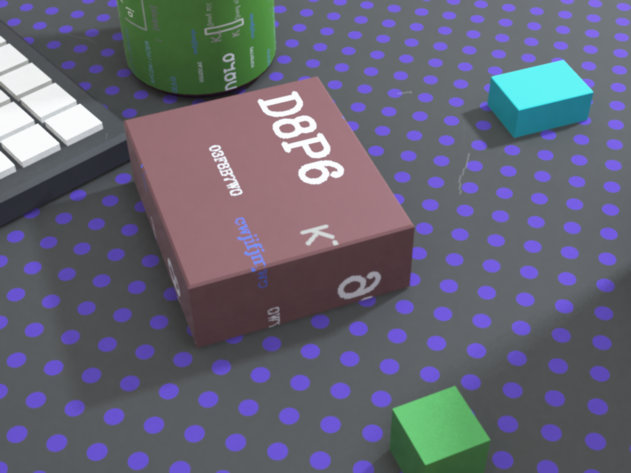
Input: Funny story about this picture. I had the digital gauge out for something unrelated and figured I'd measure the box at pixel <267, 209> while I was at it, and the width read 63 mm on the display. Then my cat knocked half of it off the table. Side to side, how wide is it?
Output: 63 mm
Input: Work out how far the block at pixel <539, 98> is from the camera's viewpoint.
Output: 310 mm
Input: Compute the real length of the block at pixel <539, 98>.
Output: 30 mm
